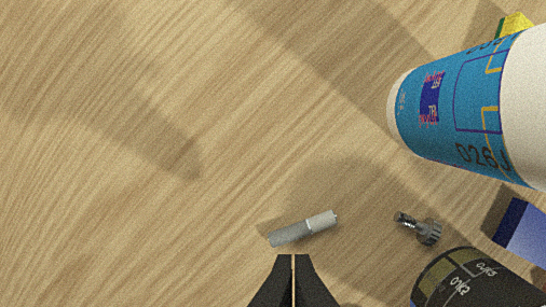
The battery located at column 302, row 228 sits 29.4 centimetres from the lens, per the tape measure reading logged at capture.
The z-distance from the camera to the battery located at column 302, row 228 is 29.4 centimetres.
